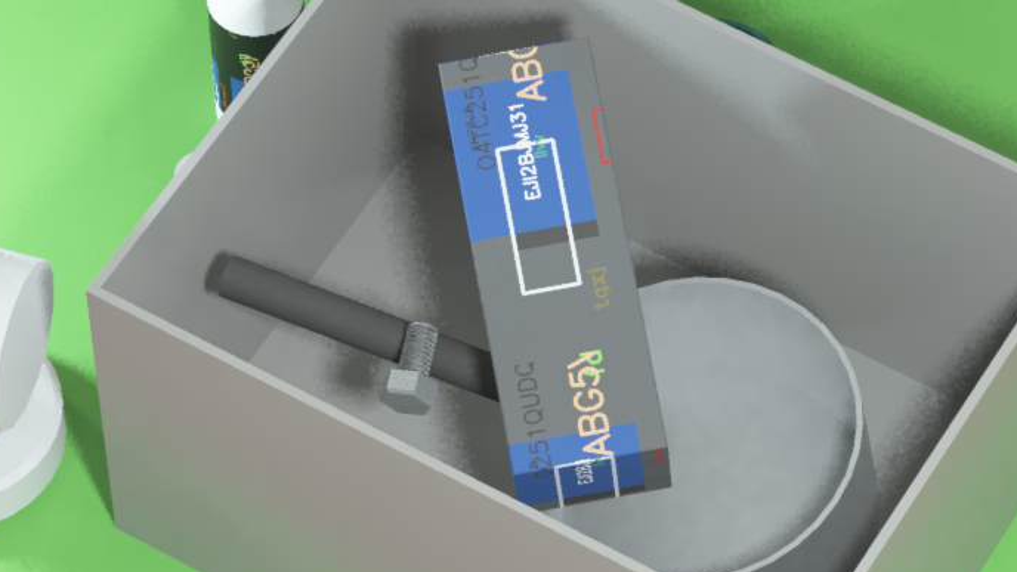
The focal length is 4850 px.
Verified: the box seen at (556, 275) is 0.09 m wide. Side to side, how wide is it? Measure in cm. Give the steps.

Real span = 9.0 cm (from the question)
So the width is 9.0 cm.
